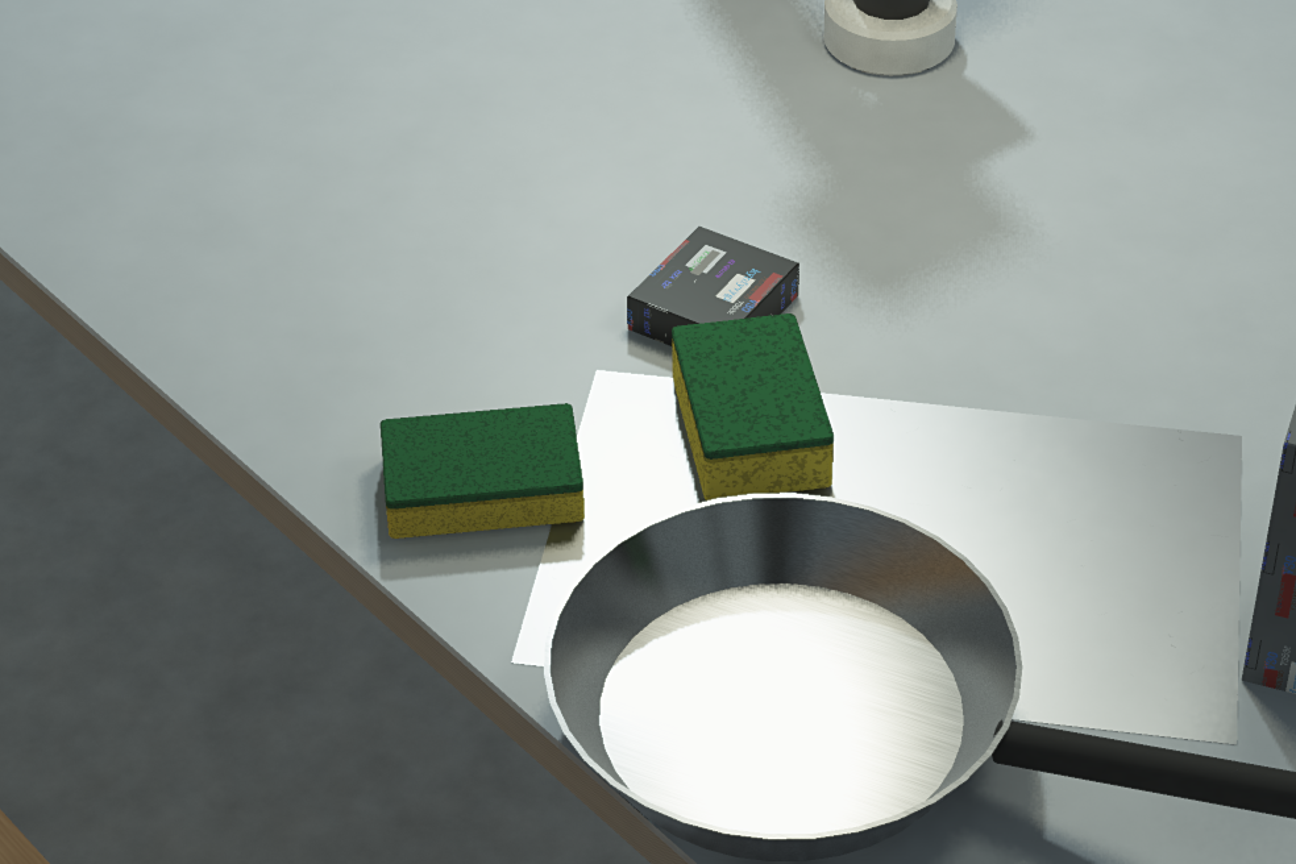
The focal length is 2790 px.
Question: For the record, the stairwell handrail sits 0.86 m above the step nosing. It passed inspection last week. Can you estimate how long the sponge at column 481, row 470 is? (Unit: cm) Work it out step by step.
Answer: Distance from the camera ≈ 152.6 cm
Edges: (384, 479), (580, 461)
Size in the image = √((580 − 384)² + (479 − 461)²) = 197 px
True size = distance from the camera × size in the image ÷ focal length = 152.6 × 197 ÷ 2790 = 10.8 cm
